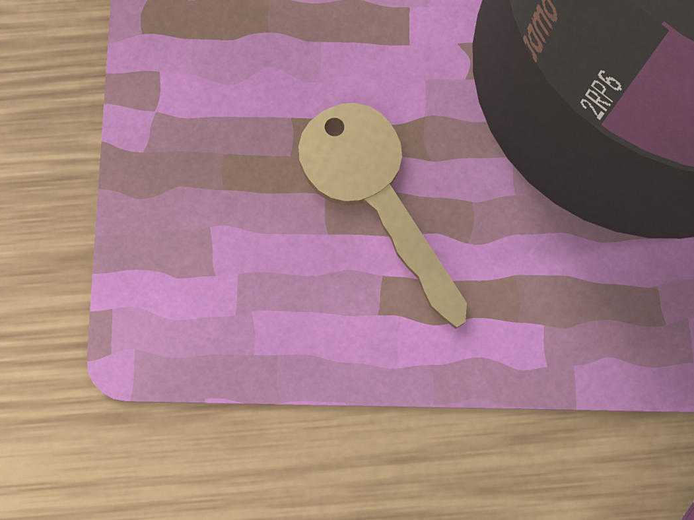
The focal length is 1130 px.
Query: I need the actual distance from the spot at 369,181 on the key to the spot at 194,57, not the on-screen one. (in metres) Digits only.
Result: 0.045
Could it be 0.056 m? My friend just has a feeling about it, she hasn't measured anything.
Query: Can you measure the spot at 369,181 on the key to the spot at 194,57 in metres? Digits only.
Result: 0.045
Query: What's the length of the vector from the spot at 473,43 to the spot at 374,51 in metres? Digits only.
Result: 0.021
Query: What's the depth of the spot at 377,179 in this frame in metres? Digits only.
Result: 0.224
